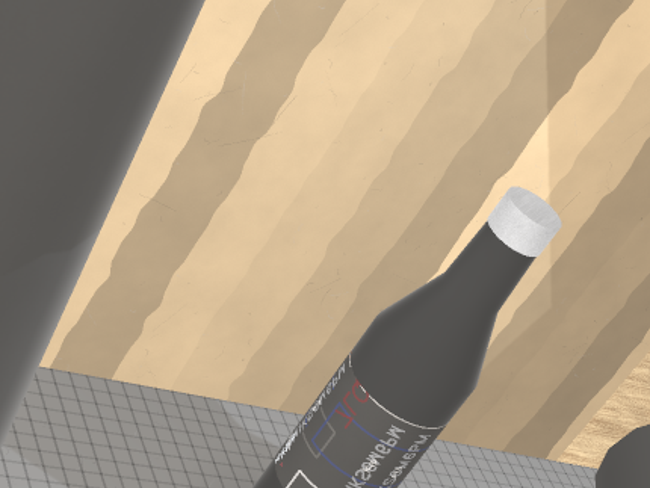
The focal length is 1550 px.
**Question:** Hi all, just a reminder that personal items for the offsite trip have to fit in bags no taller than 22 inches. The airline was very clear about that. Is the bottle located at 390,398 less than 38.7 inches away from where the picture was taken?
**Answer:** yep

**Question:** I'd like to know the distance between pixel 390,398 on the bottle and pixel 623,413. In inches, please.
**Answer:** approx. 76.2 inches

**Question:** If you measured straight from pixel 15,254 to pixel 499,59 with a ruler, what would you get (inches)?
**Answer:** approx. 30.8 inches

